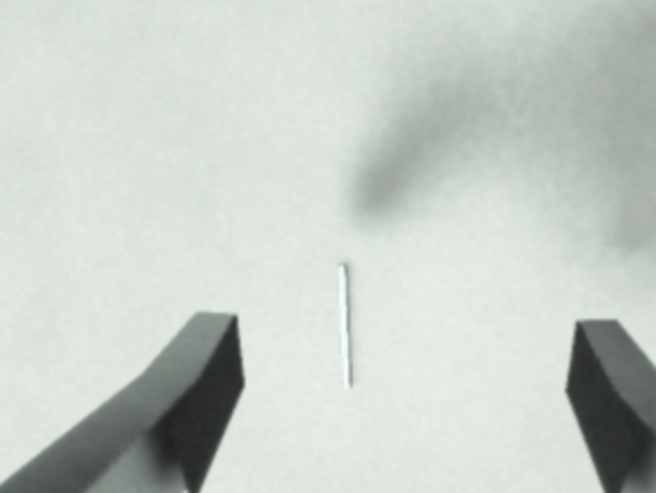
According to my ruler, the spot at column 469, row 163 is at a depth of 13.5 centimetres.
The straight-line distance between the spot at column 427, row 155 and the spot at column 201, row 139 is 6 centimetres.
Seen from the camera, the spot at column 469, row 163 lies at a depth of 13.5 centimetres.
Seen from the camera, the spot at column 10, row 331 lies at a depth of 20.2 centimetres.
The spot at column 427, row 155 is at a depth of 13.8 centimetres.
